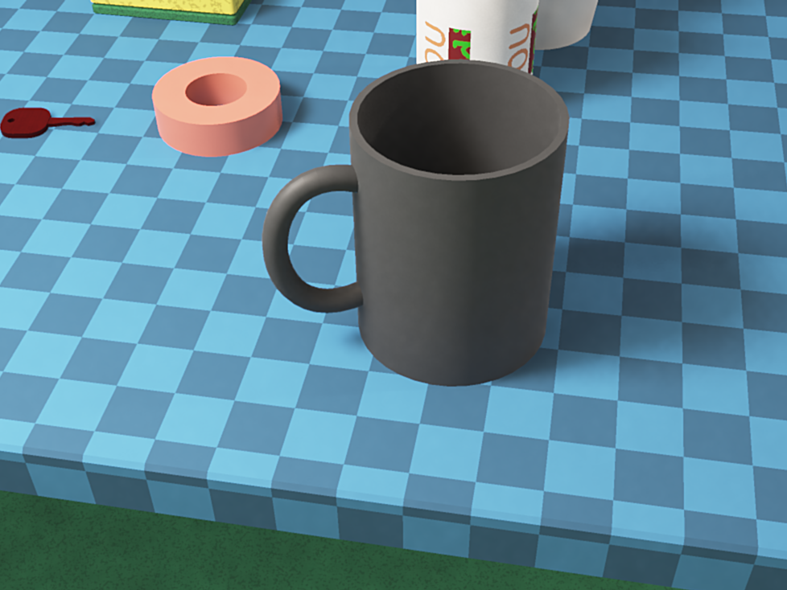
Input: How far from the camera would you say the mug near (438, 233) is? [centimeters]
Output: 38.8
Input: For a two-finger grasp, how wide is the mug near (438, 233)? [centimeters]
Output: 10.5
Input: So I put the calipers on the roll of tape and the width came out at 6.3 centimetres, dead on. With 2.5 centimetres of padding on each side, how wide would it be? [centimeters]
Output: 11.3
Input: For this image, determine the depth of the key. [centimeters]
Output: 58.8
